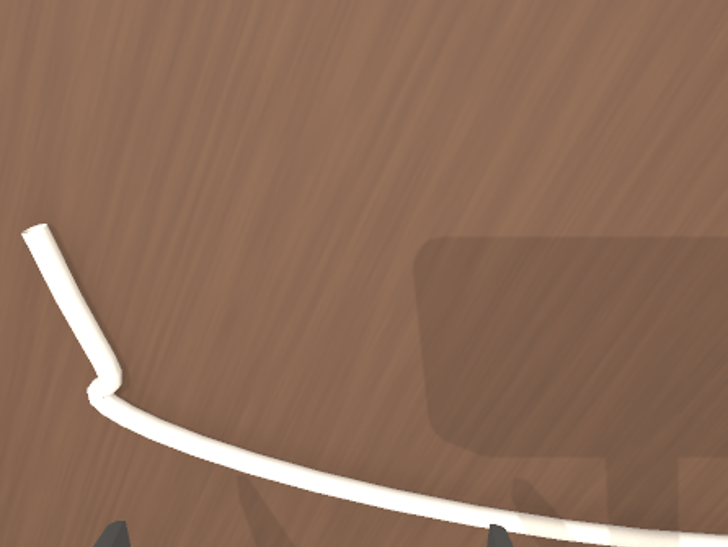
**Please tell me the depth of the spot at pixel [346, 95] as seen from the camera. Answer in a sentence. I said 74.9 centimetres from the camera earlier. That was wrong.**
Its depth is about 12.5 centimetres.

